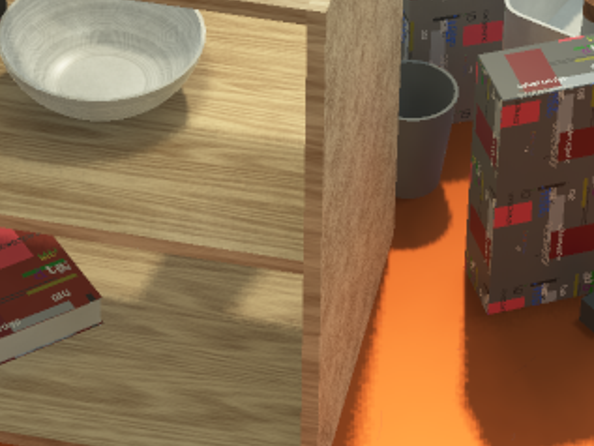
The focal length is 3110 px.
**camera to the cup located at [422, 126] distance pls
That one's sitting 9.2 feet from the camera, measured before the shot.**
Depth: 9.2 feet.

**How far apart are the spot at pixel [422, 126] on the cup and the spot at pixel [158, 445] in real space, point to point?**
1.3 feet

